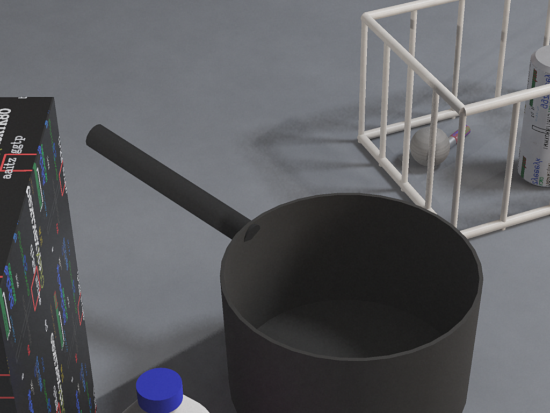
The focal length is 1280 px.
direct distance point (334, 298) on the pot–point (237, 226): 139 mm
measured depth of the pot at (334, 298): 1116 mm
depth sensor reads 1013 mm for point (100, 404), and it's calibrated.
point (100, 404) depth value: 1013 mm
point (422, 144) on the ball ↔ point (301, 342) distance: 279 mm
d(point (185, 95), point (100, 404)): 462 mm
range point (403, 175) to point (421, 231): 197 mm
